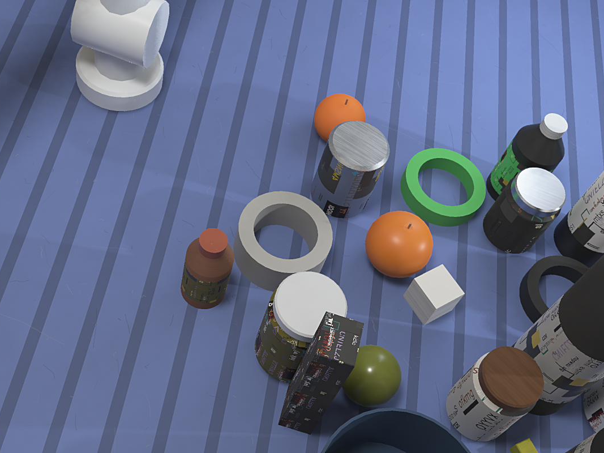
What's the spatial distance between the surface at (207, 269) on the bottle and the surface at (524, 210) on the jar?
39 centimetres
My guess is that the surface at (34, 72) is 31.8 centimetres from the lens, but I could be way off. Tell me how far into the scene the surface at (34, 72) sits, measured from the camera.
106.7 centimetres
